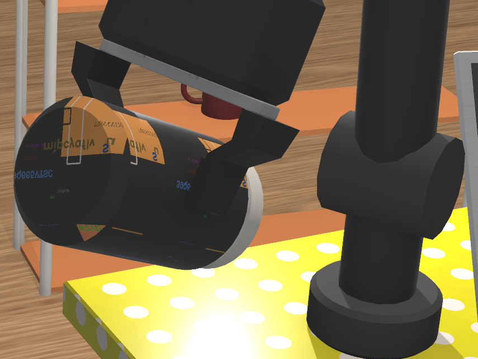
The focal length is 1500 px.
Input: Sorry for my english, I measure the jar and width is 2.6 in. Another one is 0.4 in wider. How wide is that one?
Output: That would be 3 in.
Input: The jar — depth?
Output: Along the camera's viewing axis, the jar is 25.7 in out.
